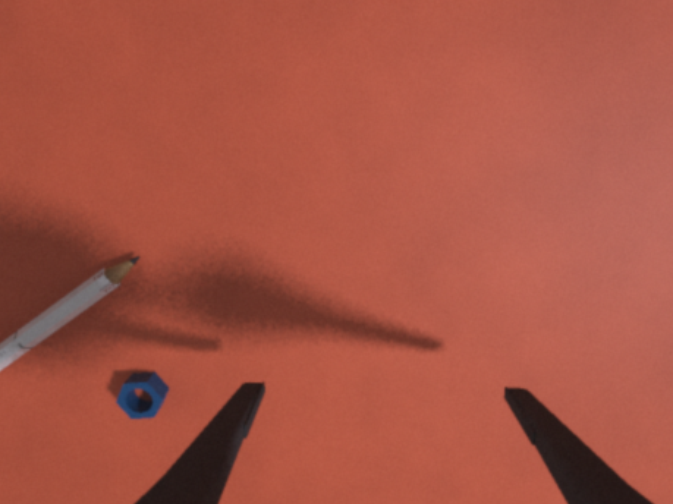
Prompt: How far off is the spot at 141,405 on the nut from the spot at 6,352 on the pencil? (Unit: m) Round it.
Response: ~0.05 m

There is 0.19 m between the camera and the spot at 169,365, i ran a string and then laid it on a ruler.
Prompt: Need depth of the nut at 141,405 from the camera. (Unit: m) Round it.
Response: ~0.19 m

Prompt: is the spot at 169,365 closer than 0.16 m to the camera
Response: nope

